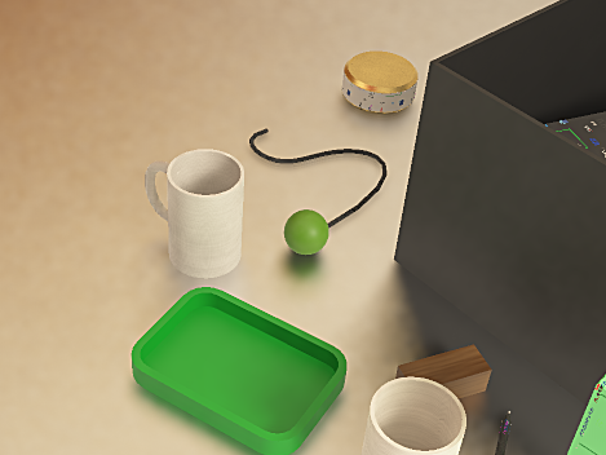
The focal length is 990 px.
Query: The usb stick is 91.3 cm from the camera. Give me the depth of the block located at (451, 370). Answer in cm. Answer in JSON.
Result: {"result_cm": 81.4}
